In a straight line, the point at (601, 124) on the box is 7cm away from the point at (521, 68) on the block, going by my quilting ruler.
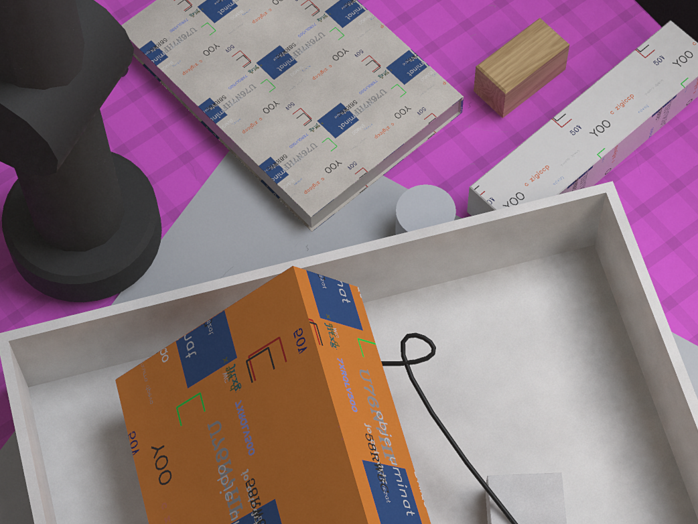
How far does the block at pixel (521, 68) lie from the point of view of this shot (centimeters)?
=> 126.3
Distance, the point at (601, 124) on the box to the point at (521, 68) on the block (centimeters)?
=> 7
